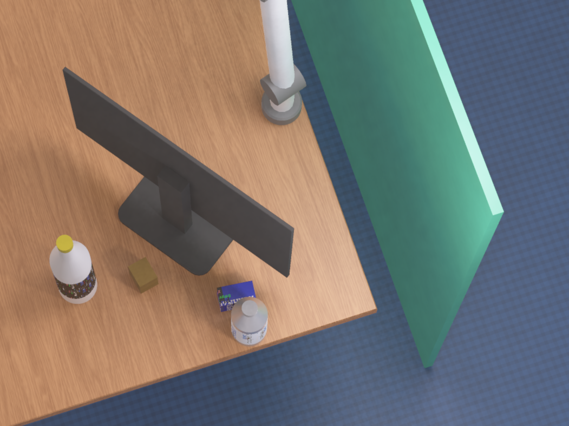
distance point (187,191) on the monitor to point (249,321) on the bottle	0.3 meters
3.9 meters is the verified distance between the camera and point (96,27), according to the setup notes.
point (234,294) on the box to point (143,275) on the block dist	0.2 meters
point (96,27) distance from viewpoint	3.9 meters
